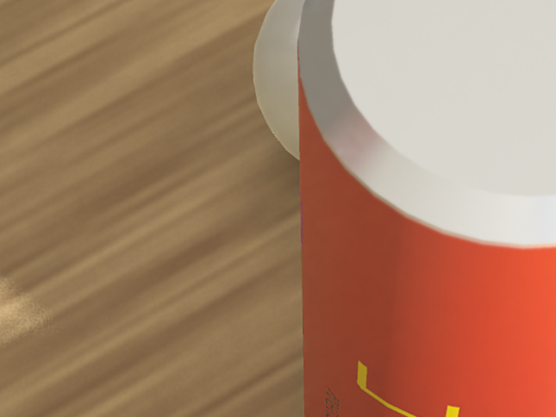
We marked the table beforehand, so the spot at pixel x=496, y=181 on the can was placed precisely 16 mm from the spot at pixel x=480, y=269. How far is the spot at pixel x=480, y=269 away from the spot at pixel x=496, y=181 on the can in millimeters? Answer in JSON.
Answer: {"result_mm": 16}
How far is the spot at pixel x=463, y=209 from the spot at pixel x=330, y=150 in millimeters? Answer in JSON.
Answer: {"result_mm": 22}
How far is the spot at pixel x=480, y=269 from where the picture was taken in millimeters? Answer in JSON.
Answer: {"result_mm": 267}
